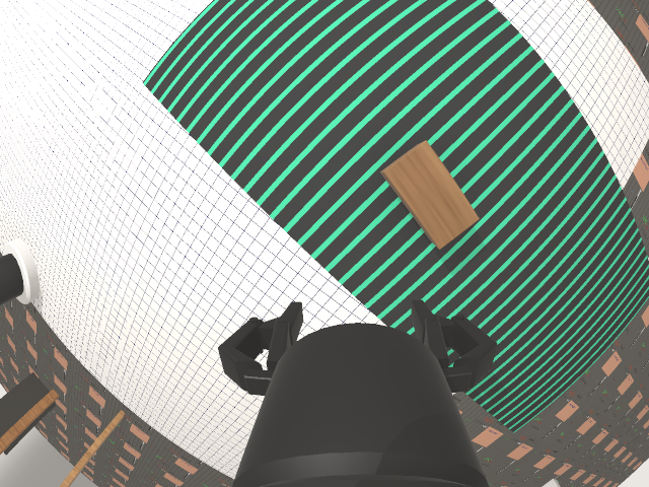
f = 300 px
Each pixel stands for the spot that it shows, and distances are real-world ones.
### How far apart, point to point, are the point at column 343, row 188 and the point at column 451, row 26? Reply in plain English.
My estimate is 15.3 cm.

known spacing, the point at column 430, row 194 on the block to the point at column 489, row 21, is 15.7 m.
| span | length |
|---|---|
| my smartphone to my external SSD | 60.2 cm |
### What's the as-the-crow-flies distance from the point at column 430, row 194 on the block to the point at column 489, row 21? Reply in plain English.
15.7 m can't be right. It looks like about 15.7 cm.

